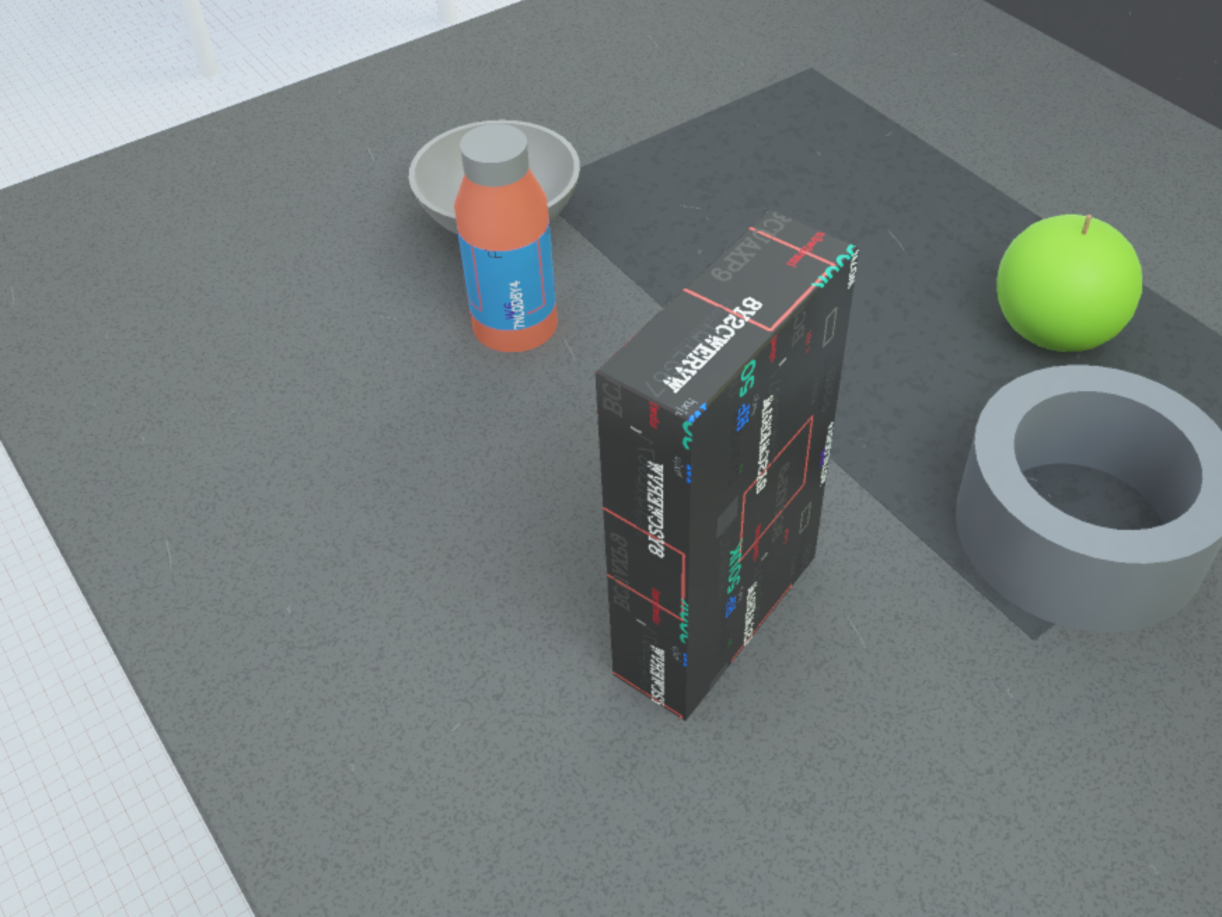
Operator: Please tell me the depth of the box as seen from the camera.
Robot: approx. 15.4 inches
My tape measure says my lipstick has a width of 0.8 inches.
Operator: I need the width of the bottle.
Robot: approx. 1.6 inches
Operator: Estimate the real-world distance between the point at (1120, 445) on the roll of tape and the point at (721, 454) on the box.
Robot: approx. 9.8 inches
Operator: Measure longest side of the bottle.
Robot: approx. 4.5 inches
